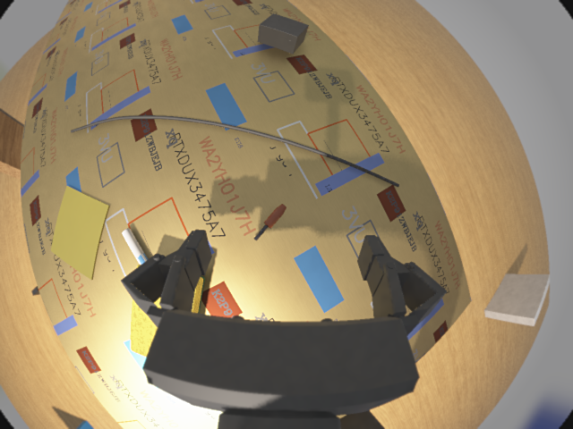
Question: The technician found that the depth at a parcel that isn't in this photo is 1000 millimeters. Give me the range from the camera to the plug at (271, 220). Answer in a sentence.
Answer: The distance from the camera to the plug at (271, 220) is 202 millimeters.

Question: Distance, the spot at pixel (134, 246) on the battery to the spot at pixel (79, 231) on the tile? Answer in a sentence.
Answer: Taking depth into account, the spot at pixel (134, 246) on the battery and the spot at pixel (79, 231) on the tile are 93 millimeters apart.

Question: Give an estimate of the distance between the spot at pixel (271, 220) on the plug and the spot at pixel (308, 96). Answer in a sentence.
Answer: Measured point to point, the spot at pixel (271, 220) on the plug and the spot at pixel (308, 96) are 161 millimeters apart.

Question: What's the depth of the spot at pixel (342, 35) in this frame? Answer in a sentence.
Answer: The z-distance from the camera to the spot at pixel (342, 35) is 1427 millimeters.

